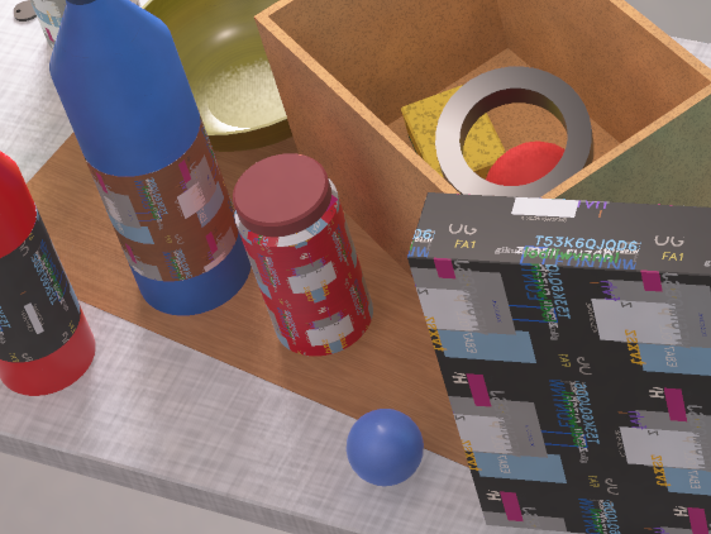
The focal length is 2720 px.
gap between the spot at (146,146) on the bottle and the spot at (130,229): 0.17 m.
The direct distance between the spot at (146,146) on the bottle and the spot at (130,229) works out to 0.17 m.
